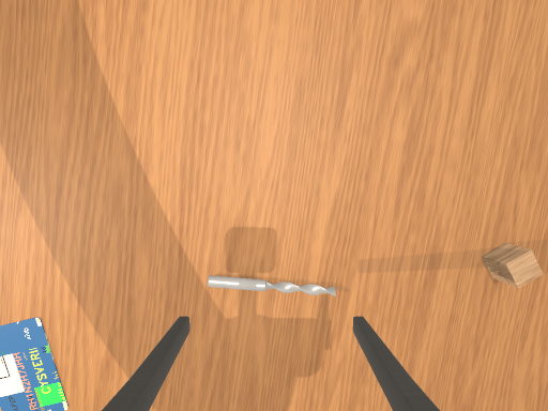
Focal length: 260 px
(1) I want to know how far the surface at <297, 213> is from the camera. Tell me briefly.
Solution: Somewhere near 221 mm.
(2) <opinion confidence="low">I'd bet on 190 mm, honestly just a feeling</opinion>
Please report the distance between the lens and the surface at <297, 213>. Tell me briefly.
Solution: Looks like 221 mm.
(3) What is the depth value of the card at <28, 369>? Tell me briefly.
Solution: Close to 220 mm.
